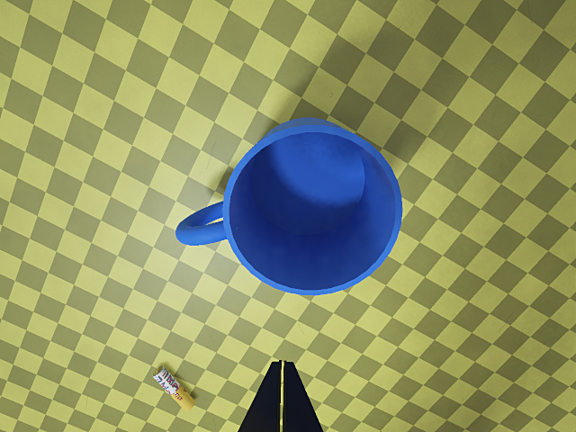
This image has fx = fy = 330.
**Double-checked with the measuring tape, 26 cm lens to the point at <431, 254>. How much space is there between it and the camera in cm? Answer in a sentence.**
The answer is 26 cm.

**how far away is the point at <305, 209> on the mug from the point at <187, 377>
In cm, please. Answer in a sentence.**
It comes to 19.6 cm.

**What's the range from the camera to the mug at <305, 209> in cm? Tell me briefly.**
24.6 cm.

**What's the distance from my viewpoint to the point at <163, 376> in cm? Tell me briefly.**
Depth: 29.4 cm.

